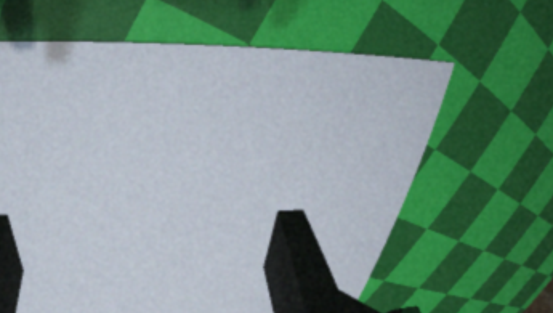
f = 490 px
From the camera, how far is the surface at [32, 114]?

0.149 m

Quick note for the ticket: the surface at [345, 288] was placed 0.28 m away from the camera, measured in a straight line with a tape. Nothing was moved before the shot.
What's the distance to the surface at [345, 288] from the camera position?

0.28 m

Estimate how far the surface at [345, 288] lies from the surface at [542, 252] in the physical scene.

0.226 m

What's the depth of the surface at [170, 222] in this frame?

0.201 m

